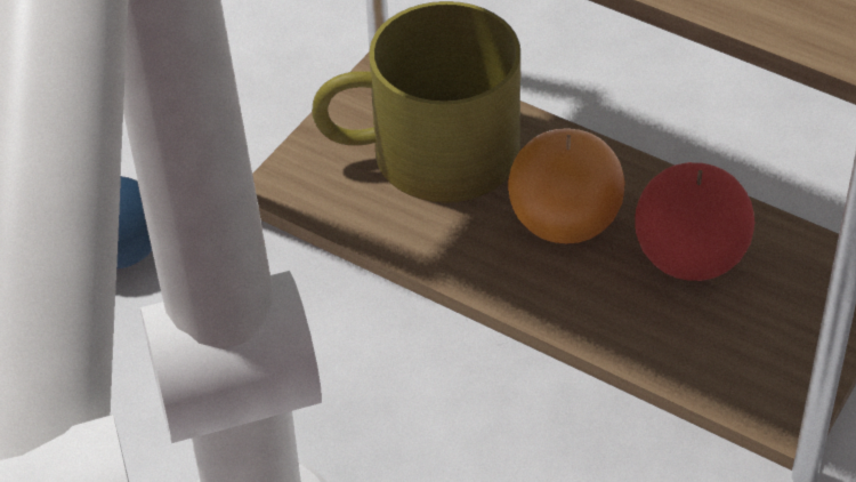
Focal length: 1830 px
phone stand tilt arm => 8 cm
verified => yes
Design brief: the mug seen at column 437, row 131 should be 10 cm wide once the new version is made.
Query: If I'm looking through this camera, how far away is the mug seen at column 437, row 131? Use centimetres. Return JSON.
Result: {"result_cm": 107.3}
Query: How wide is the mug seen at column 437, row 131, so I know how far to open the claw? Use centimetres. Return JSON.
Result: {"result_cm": 11.3}
